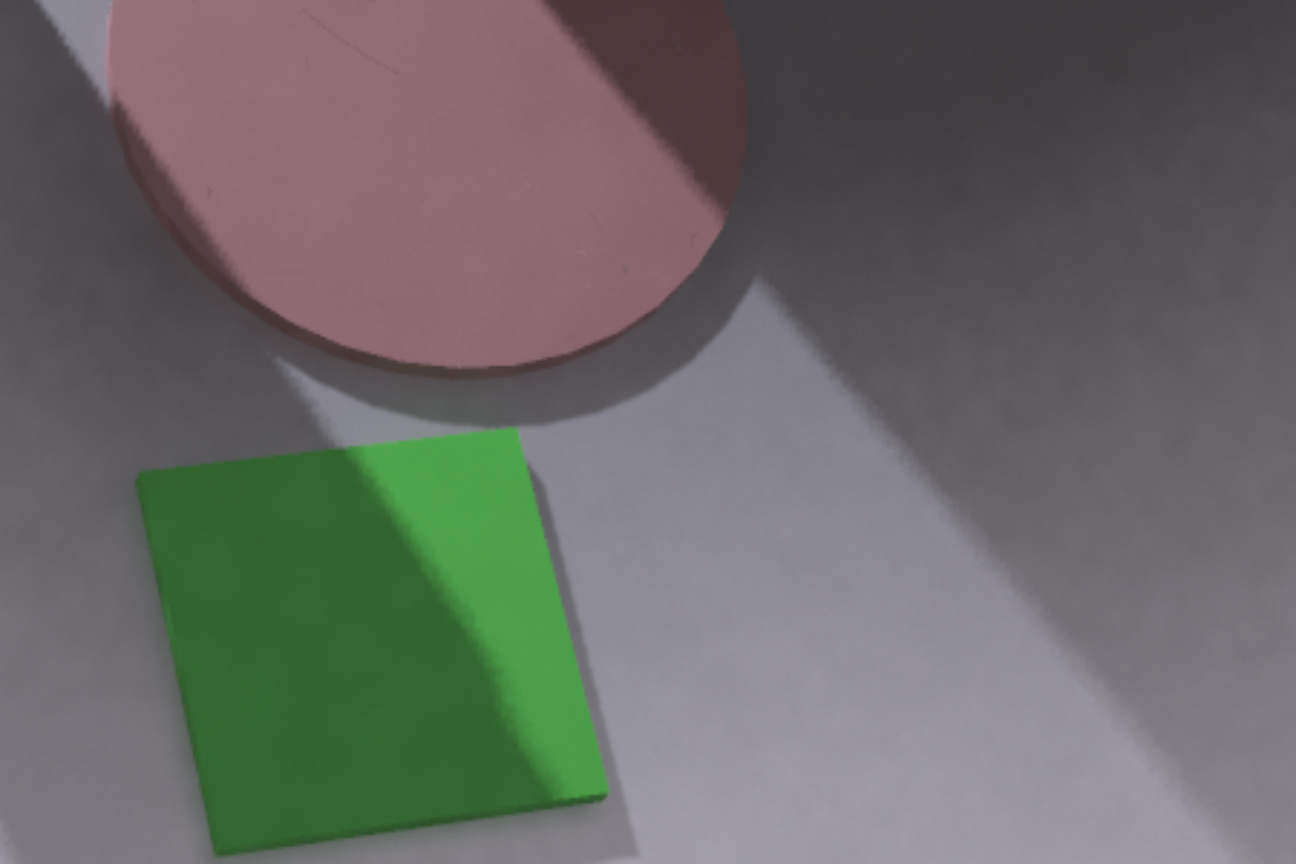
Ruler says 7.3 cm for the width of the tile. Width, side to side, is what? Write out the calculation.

Real span ≈ 7.3 cm (as stated)
Answer: 7.3 cm
